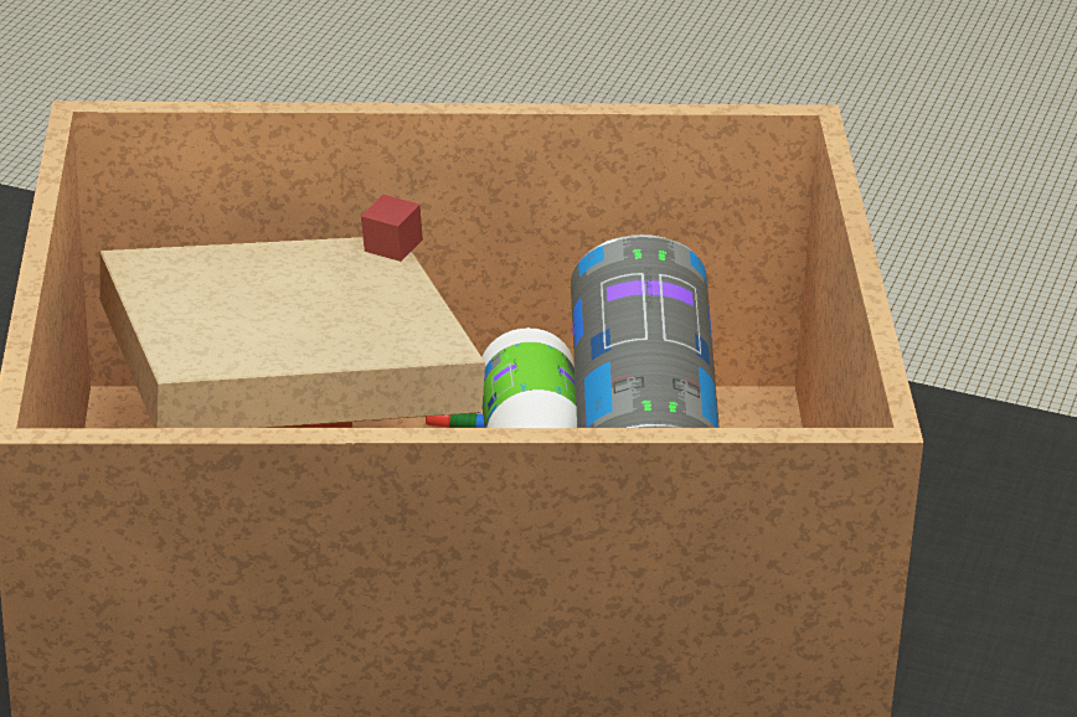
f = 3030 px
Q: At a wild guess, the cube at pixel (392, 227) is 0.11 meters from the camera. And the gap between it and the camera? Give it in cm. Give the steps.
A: Physical size: about 3.3 cm
Endpoints: (362, 219), (423, 236)
Apparent size = sqrt((423 - 362)^2 + (236 - 219)^2) = 63 px
Distance = focal length * physical size / apparent size = 3030 * 3.3 / 63 = 158.7 cm
